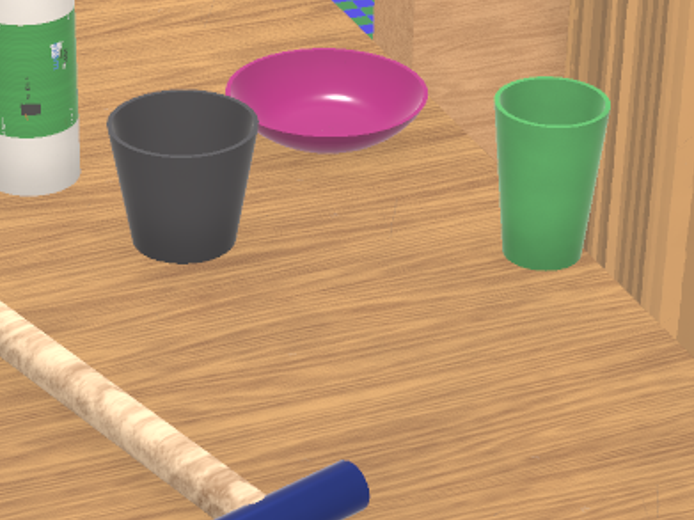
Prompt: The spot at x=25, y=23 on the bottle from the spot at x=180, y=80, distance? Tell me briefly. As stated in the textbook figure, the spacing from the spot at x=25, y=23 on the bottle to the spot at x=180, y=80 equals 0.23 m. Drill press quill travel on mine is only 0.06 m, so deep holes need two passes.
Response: 0.23 m, as you mentioned.

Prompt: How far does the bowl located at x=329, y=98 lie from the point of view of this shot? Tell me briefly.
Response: Depth: 1.68 m.

